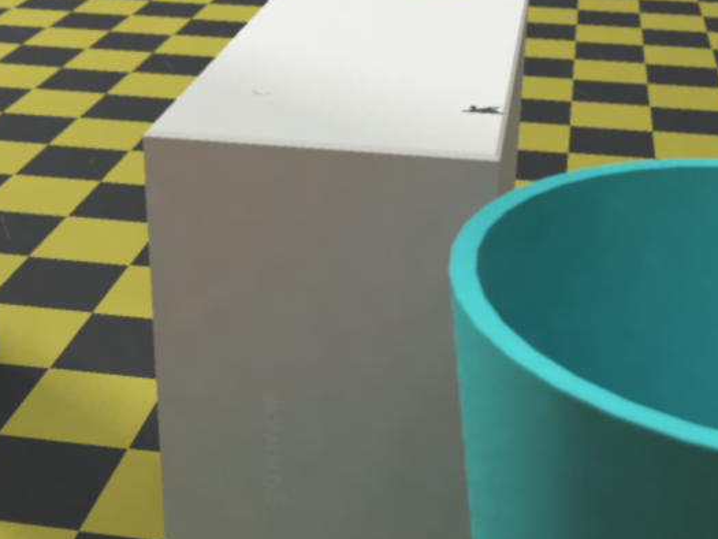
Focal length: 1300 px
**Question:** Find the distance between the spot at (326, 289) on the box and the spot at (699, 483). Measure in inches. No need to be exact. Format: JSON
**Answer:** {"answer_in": 4}

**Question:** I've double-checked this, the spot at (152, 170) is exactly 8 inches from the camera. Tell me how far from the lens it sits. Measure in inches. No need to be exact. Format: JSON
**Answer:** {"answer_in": 8}

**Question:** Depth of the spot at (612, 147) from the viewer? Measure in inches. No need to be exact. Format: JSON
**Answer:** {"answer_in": 18}

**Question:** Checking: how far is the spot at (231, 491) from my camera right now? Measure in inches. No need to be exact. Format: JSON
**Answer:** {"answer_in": 9}

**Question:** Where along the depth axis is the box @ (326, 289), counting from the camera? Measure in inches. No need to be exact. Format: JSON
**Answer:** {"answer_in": 8}

